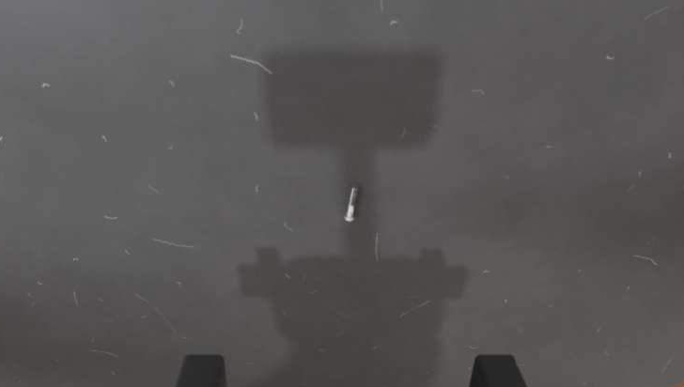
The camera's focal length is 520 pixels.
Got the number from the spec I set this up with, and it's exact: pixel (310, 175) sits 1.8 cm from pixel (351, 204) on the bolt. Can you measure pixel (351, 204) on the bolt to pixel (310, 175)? 1.8 cm
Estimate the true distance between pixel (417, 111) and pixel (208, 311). 12.7 cm
